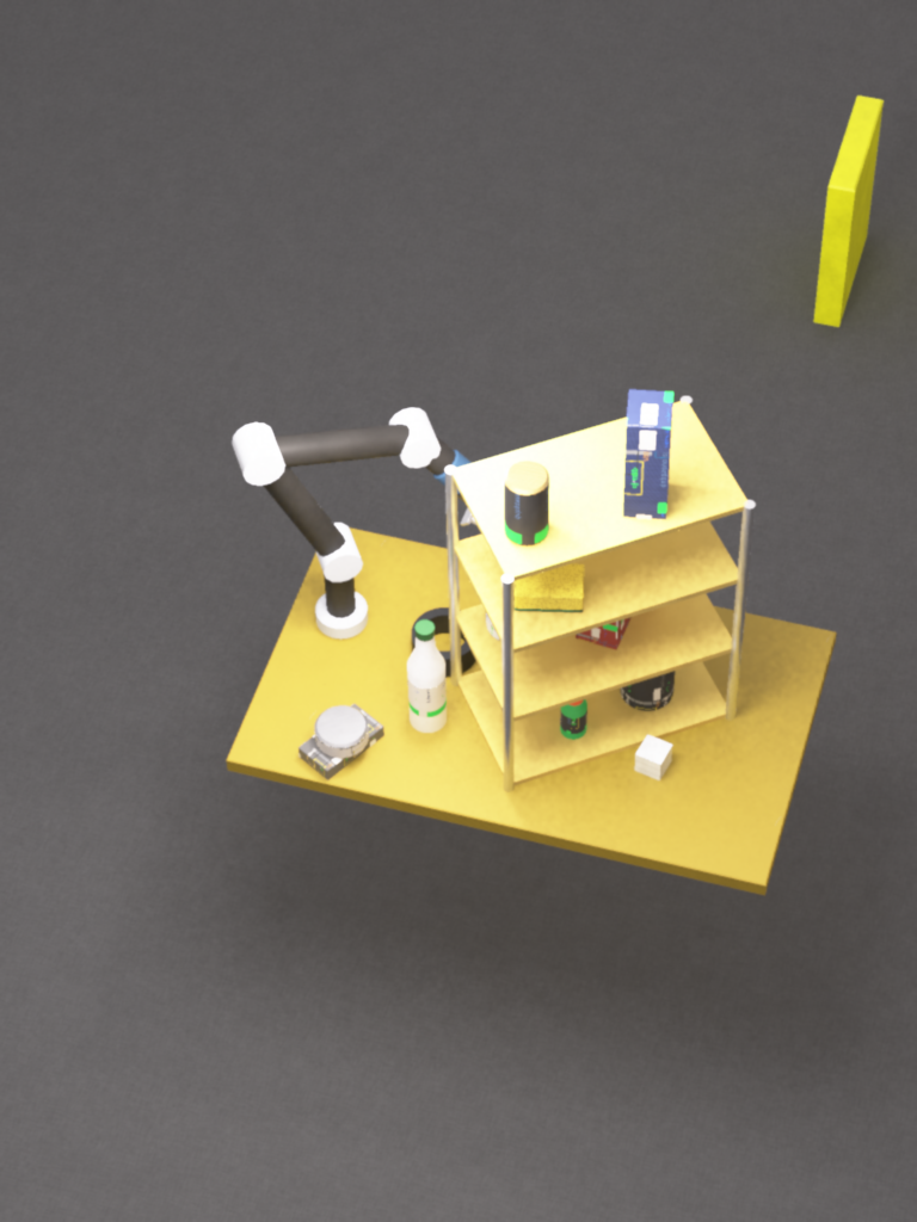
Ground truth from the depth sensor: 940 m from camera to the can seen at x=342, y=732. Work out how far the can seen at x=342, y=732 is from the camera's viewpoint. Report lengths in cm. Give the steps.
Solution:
940 m can't be right, so I'll go by the picture.
Real size ≈ 8.3 cm
Edge pixels: (315, 731), (368, 731)
Apparent size = 368 − 315 = 53 px
Focal length ≈ 2990 px
Depth = focal length × real size ÷ apparent size = 2990 × 8.3 ÷ 53 = 468.2 cm
